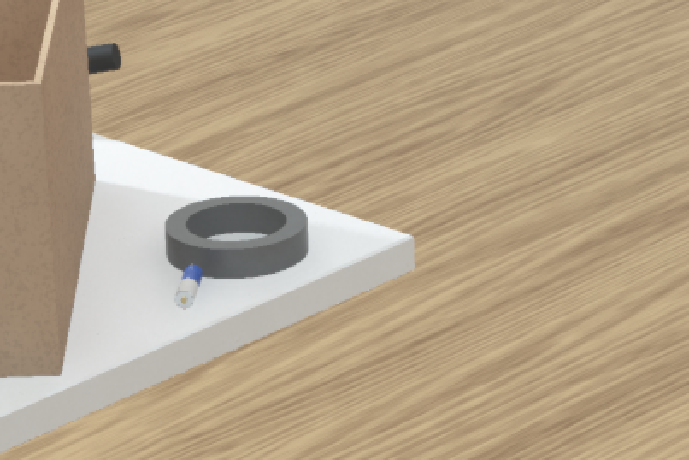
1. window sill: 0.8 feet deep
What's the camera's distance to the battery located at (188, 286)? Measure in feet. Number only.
10.4
